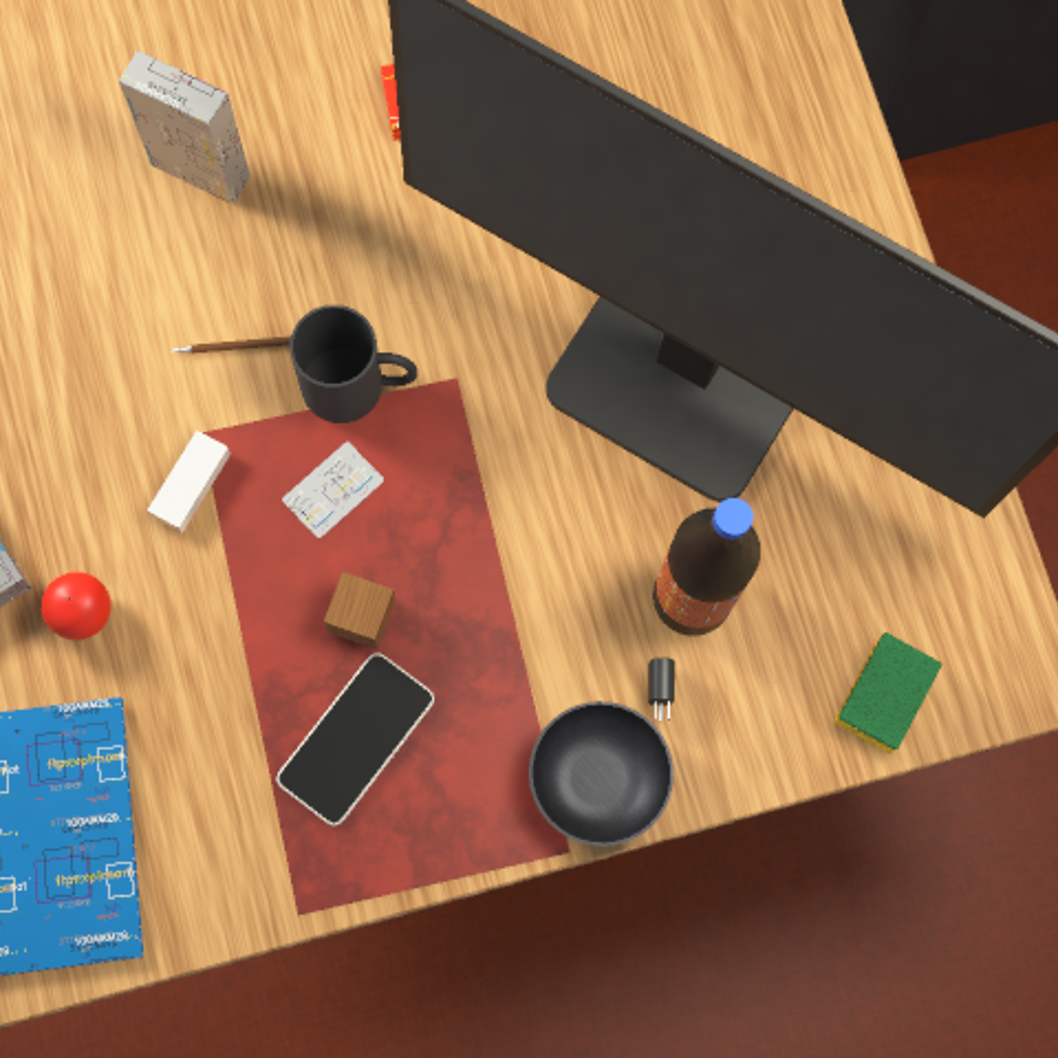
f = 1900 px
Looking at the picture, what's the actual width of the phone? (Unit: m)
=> 0.07
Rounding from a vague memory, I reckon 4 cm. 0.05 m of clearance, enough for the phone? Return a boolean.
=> False
